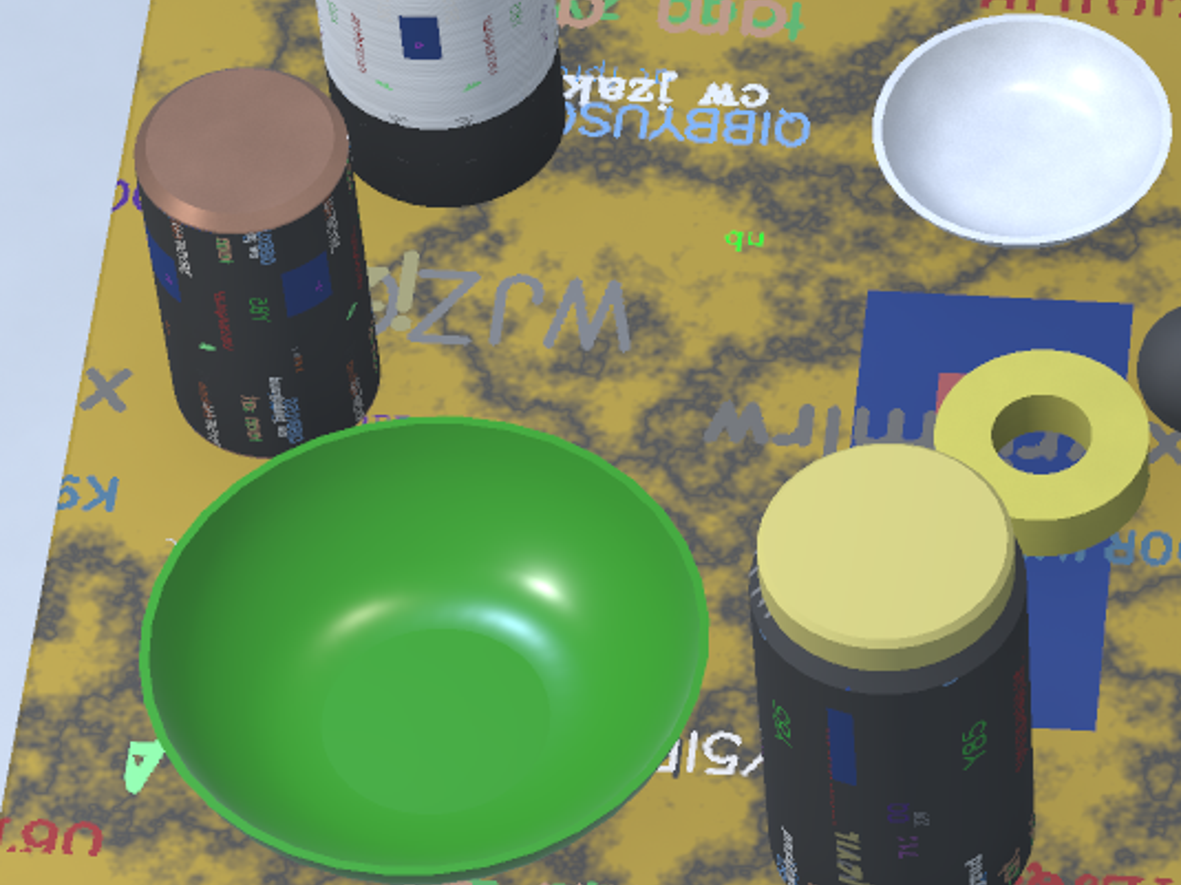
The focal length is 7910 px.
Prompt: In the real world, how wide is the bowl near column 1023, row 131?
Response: It measures about 0.1 m.

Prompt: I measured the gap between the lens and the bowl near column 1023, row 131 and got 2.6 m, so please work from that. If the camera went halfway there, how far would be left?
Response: It works out to 1.3 m.

